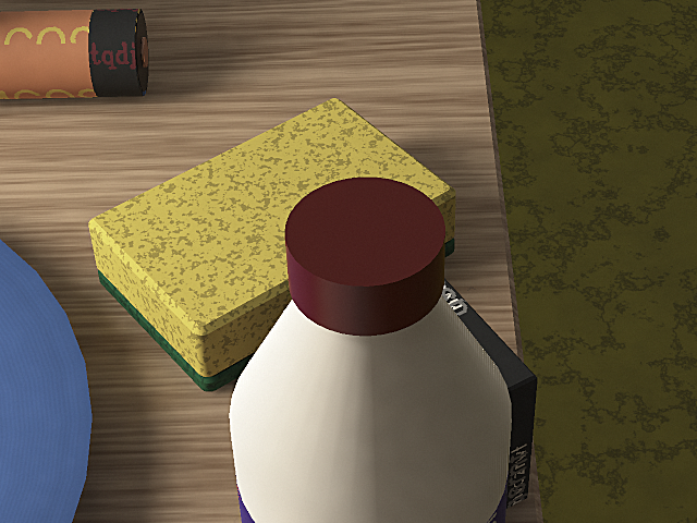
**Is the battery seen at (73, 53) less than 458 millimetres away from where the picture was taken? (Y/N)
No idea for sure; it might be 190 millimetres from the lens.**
N

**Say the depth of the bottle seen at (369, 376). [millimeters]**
292 millimetres

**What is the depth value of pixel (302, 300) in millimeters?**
288 millimetres

